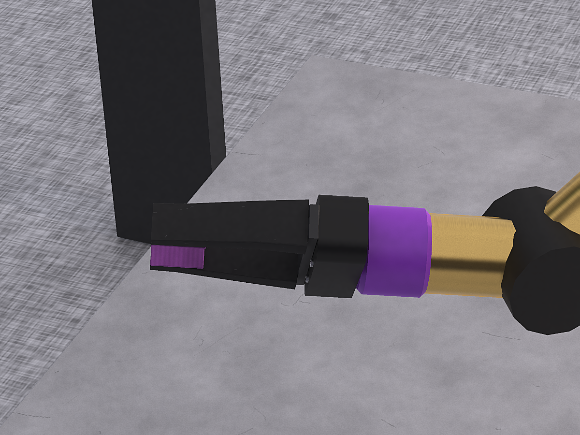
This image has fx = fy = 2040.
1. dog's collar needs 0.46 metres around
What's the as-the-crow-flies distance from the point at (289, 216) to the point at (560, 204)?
Around 0.166 metres.
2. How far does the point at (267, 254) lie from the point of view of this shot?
Around 1.248 metres.
